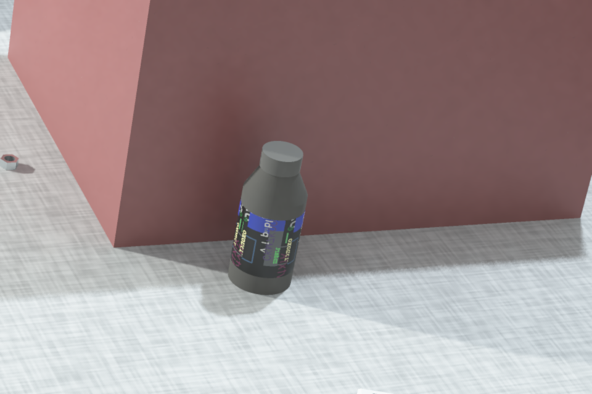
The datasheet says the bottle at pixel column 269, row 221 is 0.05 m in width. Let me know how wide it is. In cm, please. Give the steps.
Actual span ≈ 5.0 cm, as given
No estimate is needed, so the answer is 5.0 cm.
